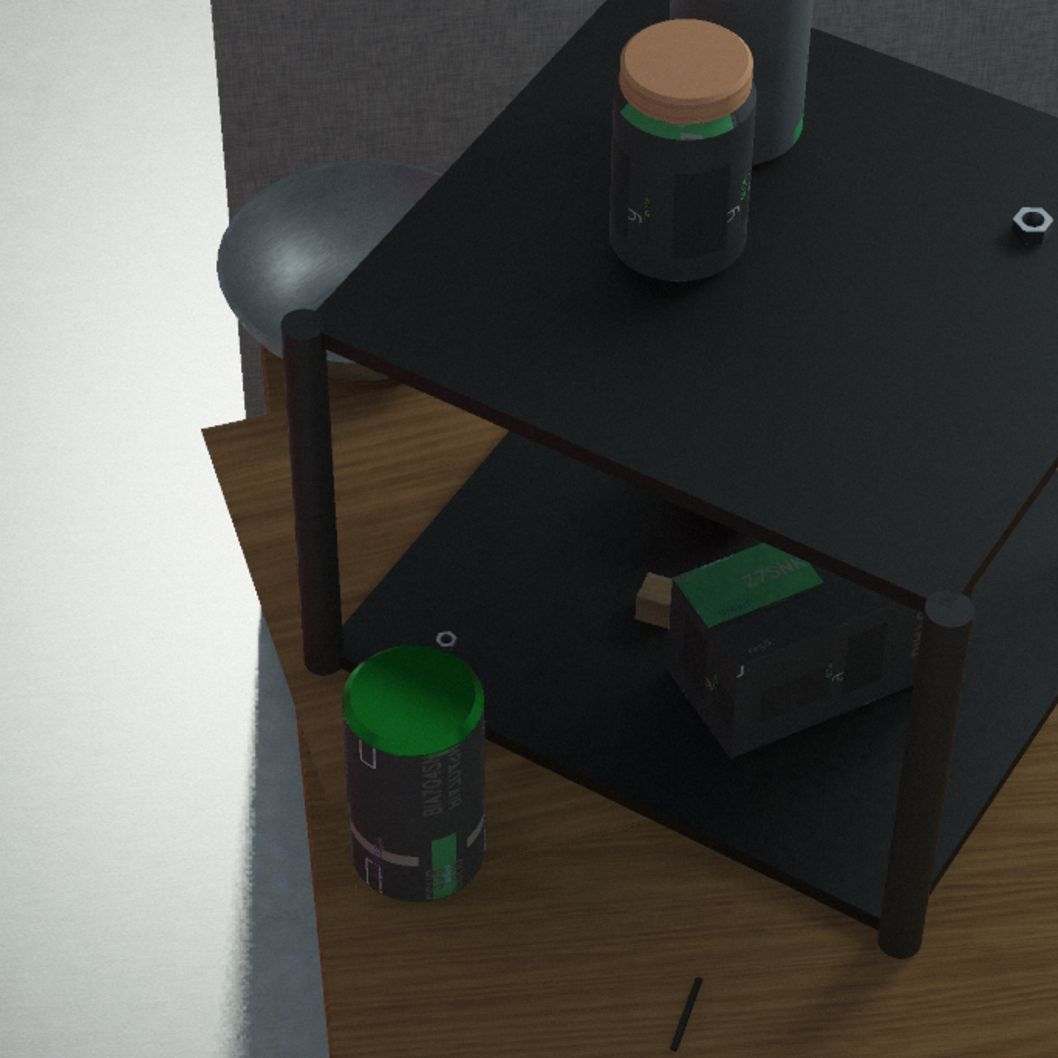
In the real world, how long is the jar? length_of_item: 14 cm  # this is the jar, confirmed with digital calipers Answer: 14 cm
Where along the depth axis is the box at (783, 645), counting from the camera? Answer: Approximately 185 cm
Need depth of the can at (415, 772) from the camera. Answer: Approximately 177 cm
